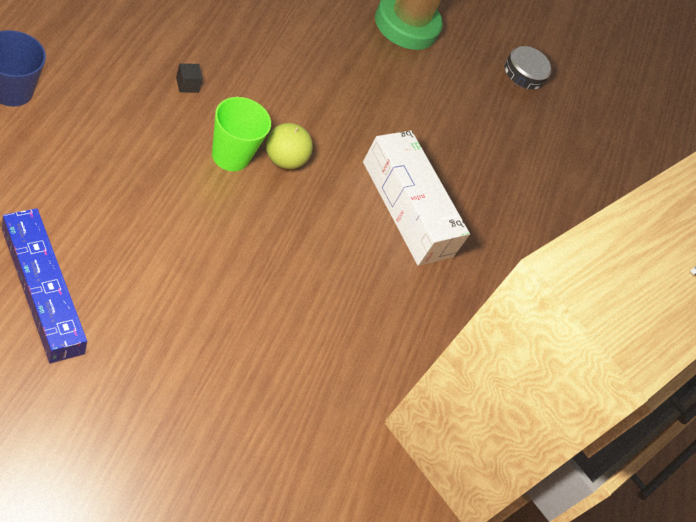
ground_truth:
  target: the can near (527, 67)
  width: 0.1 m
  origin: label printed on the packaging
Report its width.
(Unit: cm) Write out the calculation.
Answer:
Physical size: about 10.0 cm, as given
There's nothing to calculate: the width is 10.0 cm.
